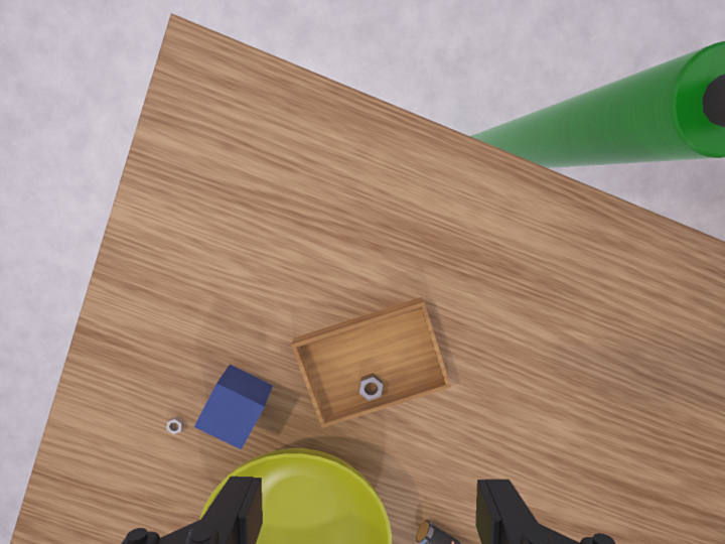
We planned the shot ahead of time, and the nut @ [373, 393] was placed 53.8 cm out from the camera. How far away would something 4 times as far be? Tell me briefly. That comes to 215.2 cm.
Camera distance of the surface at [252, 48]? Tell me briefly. The camera is 48.6 cm from the surface at [252, 48].
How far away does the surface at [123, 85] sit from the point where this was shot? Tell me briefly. Depth: 154.1 cm.
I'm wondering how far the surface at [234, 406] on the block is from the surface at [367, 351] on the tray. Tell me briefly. I get 14.5 cm.
